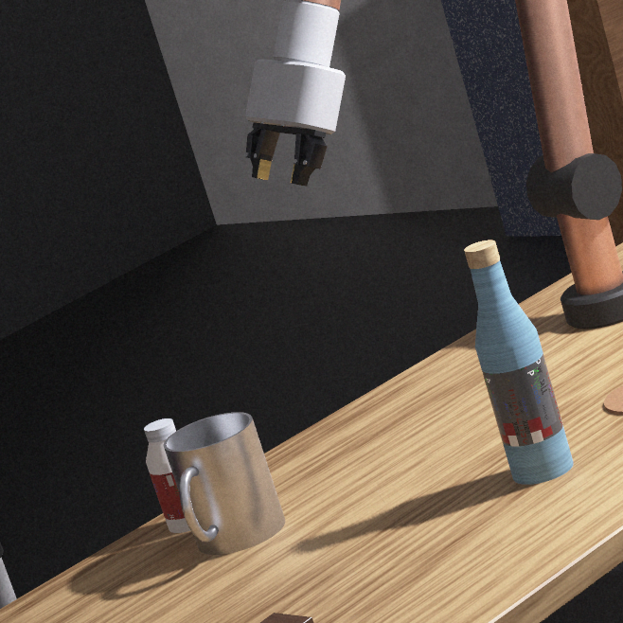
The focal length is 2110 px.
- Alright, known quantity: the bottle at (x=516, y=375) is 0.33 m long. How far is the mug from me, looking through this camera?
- Depth: 2.82 m.
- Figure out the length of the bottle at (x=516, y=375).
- 0.33 m.
